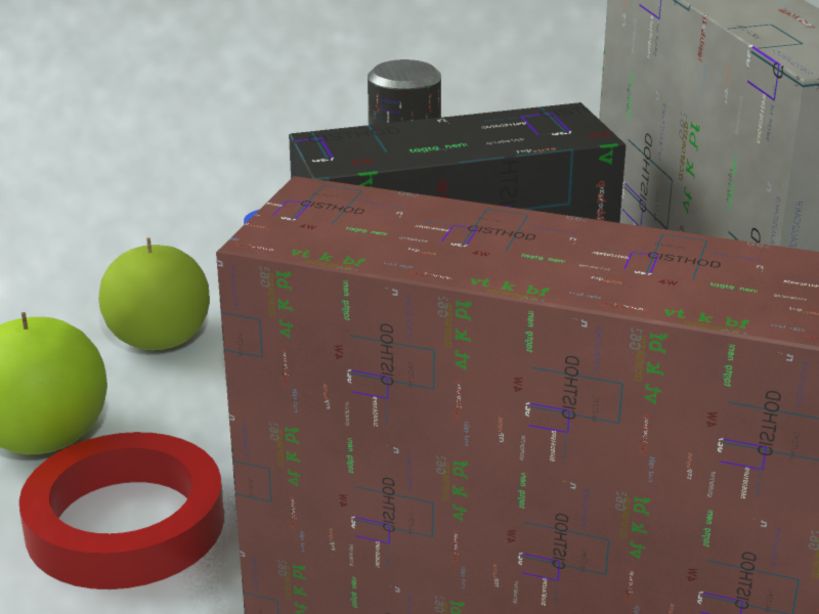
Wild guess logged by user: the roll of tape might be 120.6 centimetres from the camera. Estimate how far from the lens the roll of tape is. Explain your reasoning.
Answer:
Actual span ~ 10.4 cm
Opposite edges: (23, 527), (222, 494)
Span in pixels = sqrt((222 - 23)**2 + (527 - 494)**2) = 202 px
Focal length ~ 1390 px
Distance = focal length * actual span / span in pixels = 1390 * 10.4 / 202 = 71.6 cm
